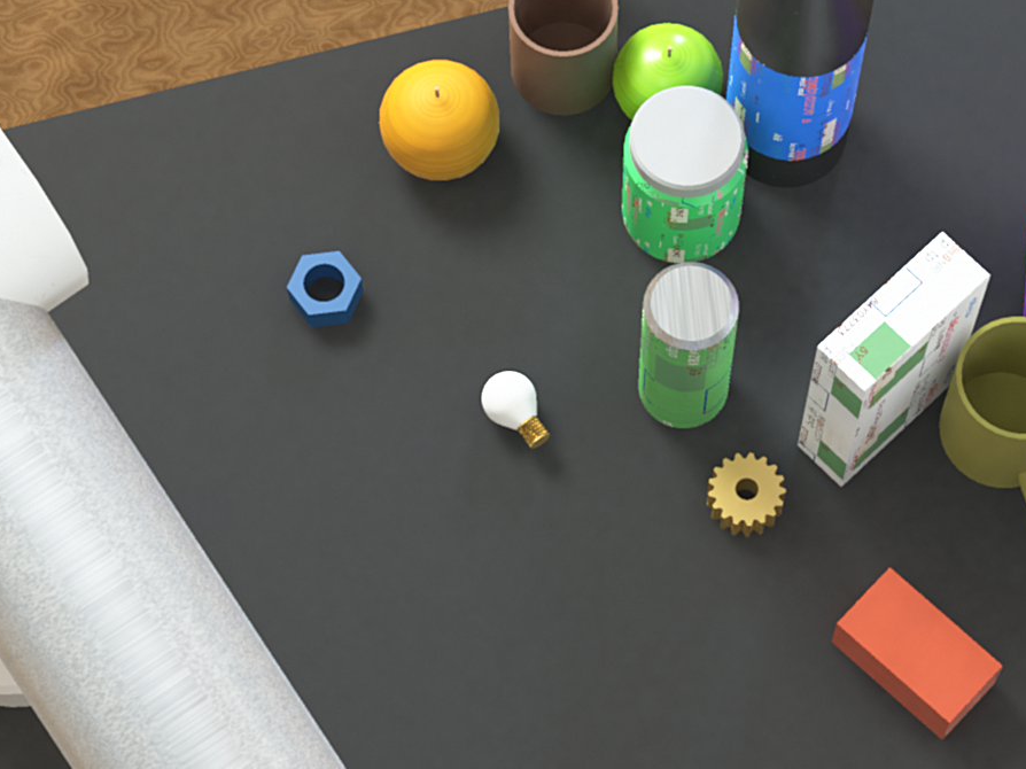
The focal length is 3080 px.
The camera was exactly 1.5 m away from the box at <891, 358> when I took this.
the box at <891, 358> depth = 1.5 m
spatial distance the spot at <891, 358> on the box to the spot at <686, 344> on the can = 0.1 m
